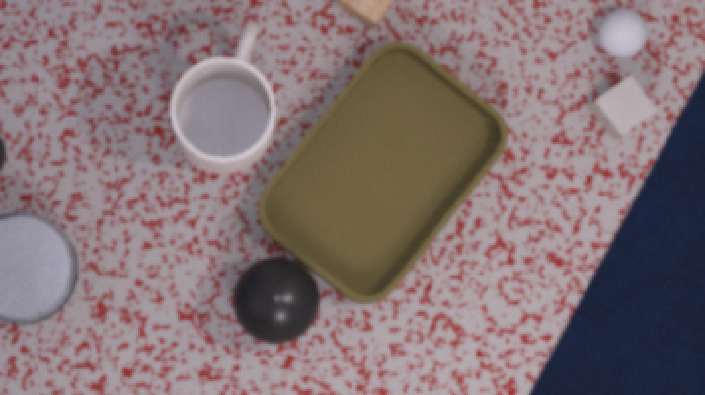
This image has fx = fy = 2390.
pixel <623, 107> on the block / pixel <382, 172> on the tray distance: 0.19 m
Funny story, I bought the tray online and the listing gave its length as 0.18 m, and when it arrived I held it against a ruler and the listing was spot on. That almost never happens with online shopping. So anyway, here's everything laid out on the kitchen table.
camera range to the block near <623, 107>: 1.78 m
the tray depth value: 1.81 m
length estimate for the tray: 0.18 m
